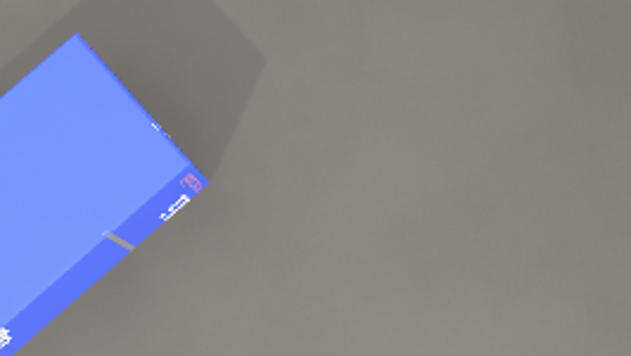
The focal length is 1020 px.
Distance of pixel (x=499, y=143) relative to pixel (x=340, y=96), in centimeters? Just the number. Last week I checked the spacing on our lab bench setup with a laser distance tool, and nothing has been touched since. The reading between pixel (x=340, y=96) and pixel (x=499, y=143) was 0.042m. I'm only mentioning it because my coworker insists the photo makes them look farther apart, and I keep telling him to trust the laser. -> 4.2
